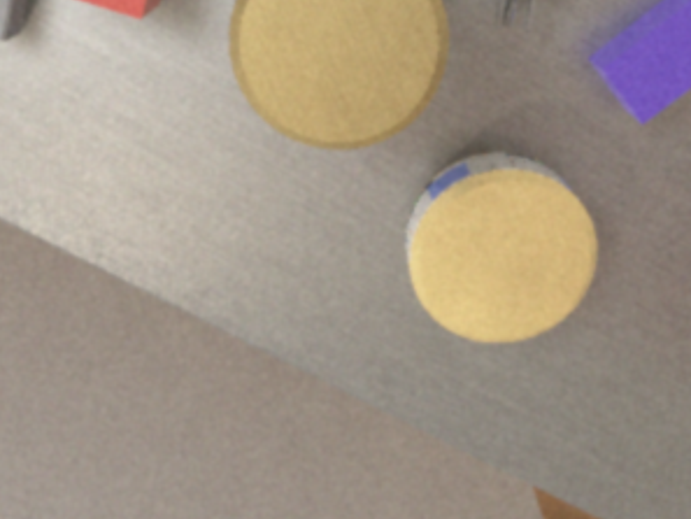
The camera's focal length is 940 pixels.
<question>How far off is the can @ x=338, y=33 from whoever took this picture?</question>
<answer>Roughly 30.9 cm.</answer>
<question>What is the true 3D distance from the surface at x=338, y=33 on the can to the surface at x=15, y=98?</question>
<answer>About 18.9 cm.</answer>
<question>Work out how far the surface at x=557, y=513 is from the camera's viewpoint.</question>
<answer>Roughly 166.1 cm from the viewpoint.</answer>
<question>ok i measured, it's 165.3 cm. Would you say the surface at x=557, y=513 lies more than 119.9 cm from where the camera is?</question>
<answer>yes</answer>
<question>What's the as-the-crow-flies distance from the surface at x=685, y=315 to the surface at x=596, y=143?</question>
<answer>It comes to 10.4 cm.</answer>
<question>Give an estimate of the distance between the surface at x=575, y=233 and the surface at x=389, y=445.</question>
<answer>I get 82.1 cm.</answer>
